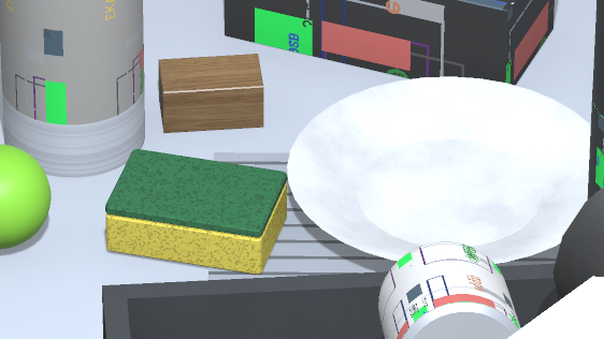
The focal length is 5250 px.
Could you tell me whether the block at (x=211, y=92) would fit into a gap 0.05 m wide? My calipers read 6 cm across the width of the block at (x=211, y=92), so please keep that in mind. no
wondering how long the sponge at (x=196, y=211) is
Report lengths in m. 0.14
